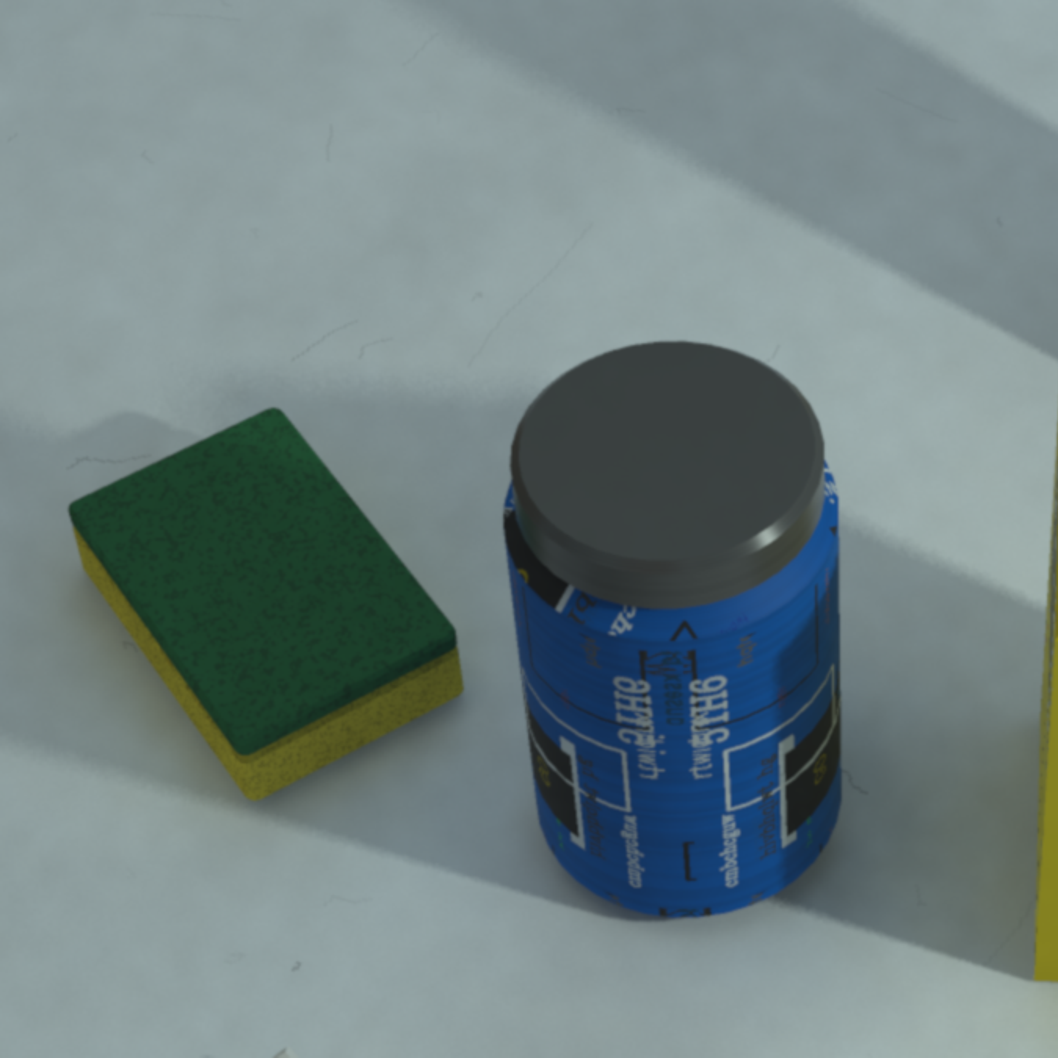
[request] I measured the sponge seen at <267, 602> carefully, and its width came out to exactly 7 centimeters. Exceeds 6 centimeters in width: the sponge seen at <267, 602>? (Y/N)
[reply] Y
